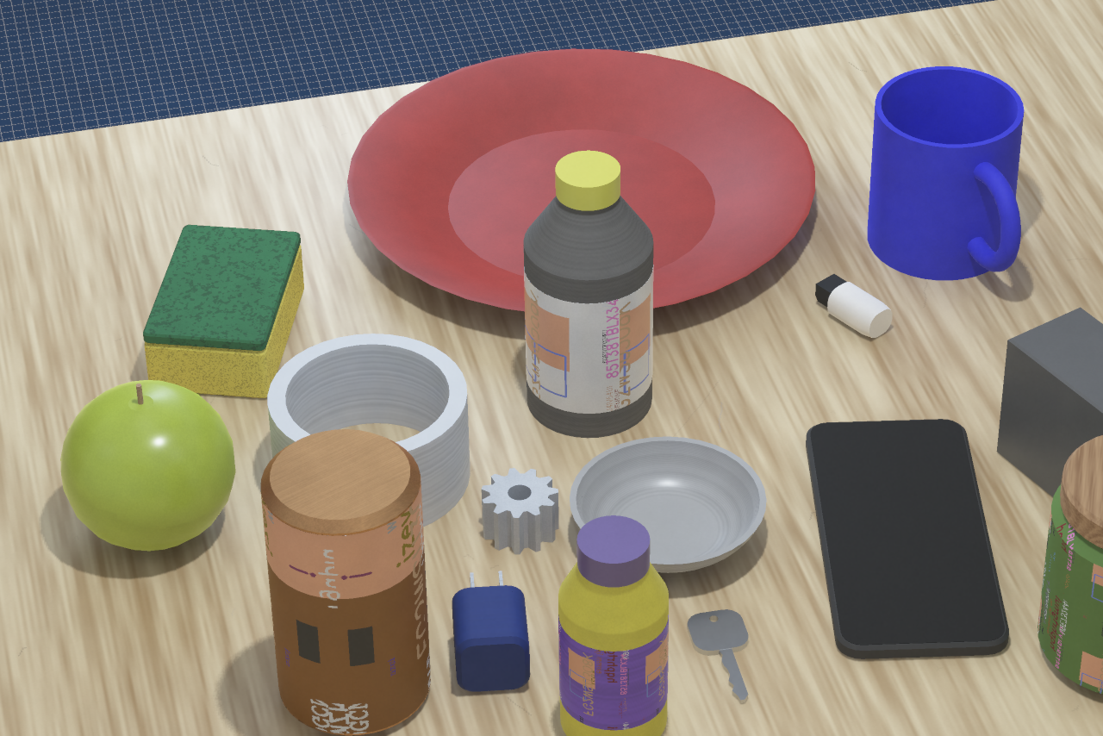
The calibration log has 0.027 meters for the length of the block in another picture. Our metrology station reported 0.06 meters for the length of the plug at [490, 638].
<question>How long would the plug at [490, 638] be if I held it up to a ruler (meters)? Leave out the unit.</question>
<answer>0.06</answer>
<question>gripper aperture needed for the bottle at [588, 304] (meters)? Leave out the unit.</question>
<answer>0.08</answer>
